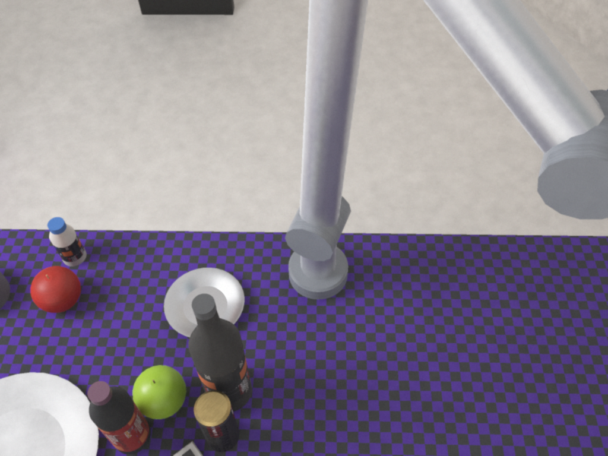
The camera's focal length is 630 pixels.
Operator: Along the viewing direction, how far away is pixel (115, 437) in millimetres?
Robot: 927
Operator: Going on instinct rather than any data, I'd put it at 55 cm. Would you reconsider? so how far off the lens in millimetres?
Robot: 927
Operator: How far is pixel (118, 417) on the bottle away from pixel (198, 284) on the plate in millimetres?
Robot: 331
